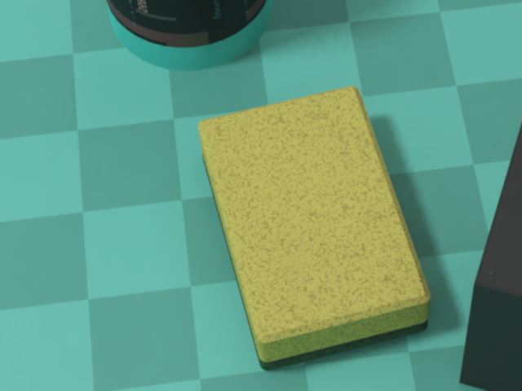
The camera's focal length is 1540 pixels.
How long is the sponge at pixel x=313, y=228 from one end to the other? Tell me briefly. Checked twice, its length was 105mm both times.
105mm.
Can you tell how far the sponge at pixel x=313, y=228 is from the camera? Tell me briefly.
590mm from the camera.
